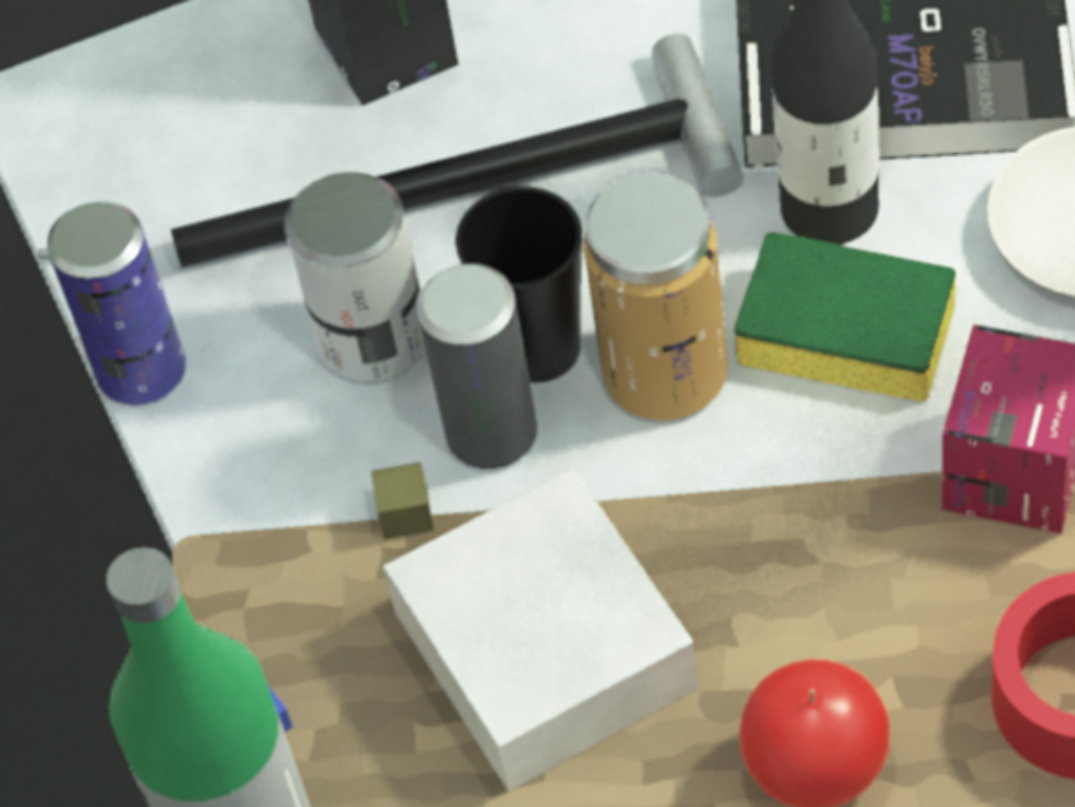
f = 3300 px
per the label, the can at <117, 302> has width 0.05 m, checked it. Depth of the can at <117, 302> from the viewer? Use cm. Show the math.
Real size = 5.0 cm (your figure)
Edges: (73, 317), (161, 288)
Size in the image = √((161 - 73)² + (317 - 288)²) = 93 px
Depth = focal length · real size / size in the image = 3300 · 5.0 / 93 = 177.4 cm
